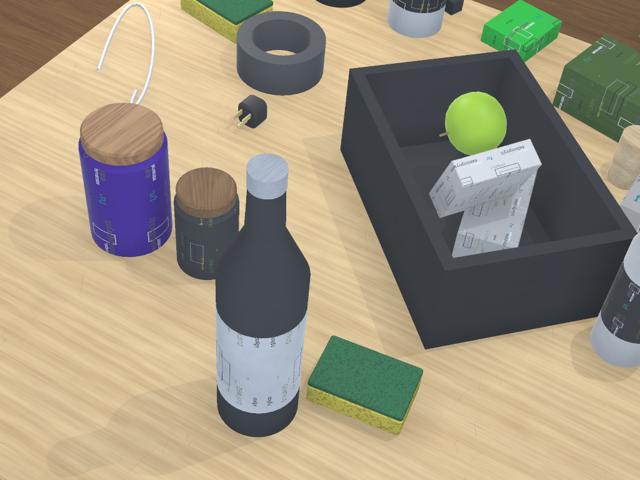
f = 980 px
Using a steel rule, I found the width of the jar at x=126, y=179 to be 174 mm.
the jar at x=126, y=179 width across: 174 mm
